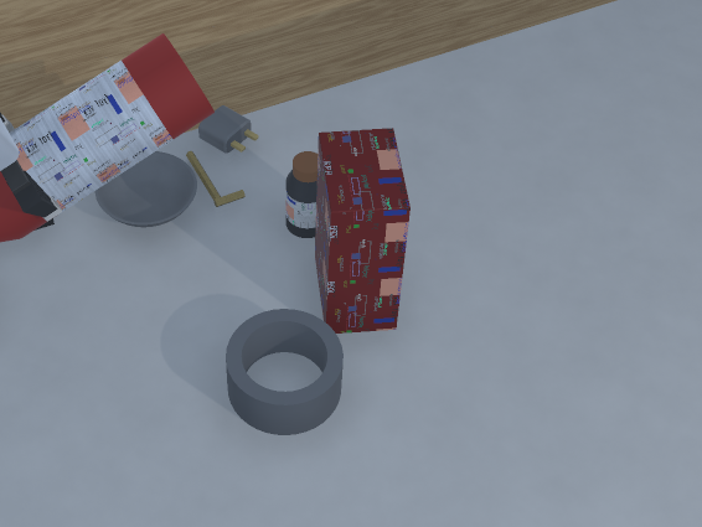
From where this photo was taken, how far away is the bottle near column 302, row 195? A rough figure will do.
117 cm
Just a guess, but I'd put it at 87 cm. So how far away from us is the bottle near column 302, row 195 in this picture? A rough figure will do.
117 cm
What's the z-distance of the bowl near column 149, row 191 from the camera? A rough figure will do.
125 cm
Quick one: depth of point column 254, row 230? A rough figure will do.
122 cm
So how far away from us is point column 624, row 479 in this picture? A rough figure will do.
106 cm
